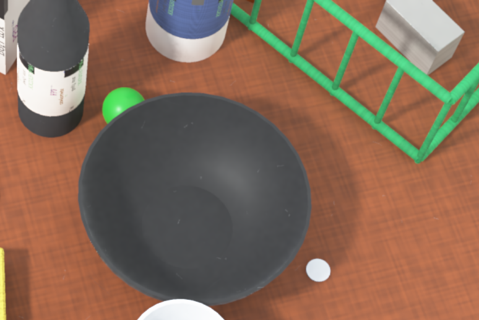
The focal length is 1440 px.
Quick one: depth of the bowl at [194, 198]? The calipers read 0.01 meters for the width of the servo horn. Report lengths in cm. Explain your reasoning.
Actual size: about 19.8 cm
Opposite edges: (78, 186), (310, 210)
Size in pixels = sqrt((310 - 78)^2 + (210 - 186)^2) = 233 px
Depth = focal length * actual size / size in pixels = 1440 * 19.8 / 233 = 122.4 cm
